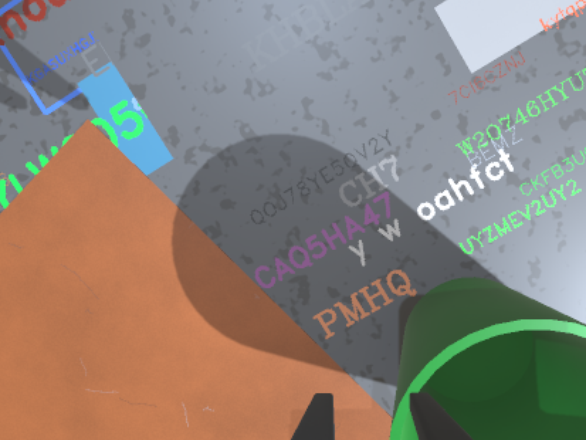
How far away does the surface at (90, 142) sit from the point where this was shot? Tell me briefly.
The surface at (90, 142) sits 0.247 m from the camera.

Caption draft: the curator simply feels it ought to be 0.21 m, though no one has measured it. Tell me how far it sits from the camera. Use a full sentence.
The camera is separated from the surface at (90, 142) by 0.247 m.

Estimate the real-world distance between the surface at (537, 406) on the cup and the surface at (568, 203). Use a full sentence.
The surface at (537, 406) on the cup and the surface at (568, 203) are 0.082 m apart.

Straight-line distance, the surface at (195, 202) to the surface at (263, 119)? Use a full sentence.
Measured point to point, the surface at (195, 202) and the surface at (263, 119) are 0.045 m apart.

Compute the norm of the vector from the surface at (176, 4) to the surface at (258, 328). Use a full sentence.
The segment joining the surface at (176, 4) and the surface at (258, 328) has a length of 0.14 m.

